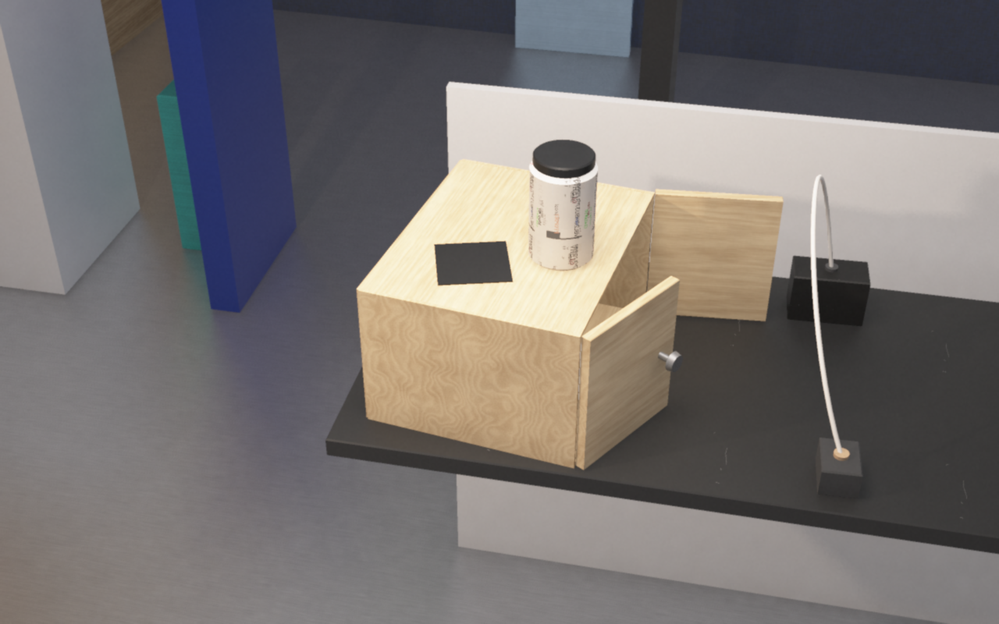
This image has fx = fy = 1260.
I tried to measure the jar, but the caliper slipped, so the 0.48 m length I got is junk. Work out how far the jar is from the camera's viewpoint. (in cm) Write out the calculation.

True size ~ 16.6 cm
Endpoints: (561, 270), (564, 140)
Size in the image = sqrt((564 - 561)**2 + (270 - 140)**2) = 130 px
Distance from the camera = focal length * true size / size in the image = 1260 * 16.6 / 130 = 160.9 cm
